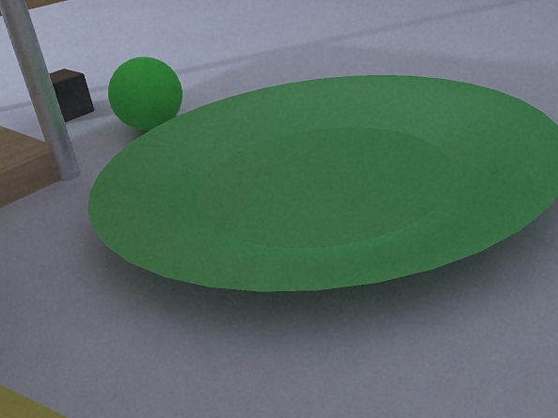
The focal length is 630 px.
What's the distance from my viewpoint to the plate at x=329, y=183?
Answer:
Somewhere near 25.4 cm.
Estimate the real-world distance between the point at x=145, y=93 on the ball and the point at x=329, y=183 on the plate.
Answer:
I'd say 12.3 cm.
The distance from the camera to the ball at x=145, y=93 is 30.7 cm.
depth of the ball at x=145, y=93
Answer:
No need to estimate: it's 30.7 cm.
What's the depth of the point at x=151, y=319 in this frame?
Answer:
Depth: 18.9 cm.
